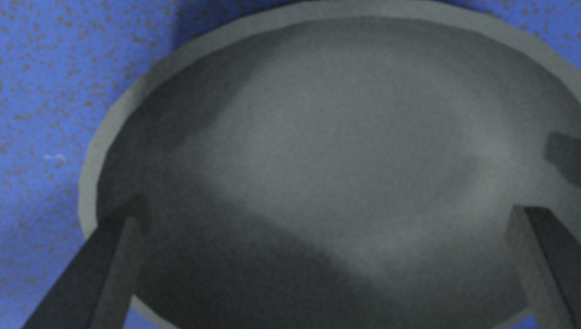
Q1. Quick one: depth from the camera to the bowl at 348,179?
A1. 133 millimeters

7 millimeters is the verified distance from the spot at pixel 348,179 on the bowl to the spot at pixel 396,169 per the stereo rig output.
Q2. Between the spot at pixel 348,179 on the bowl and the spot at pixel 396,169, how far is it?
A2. 7 millimeters

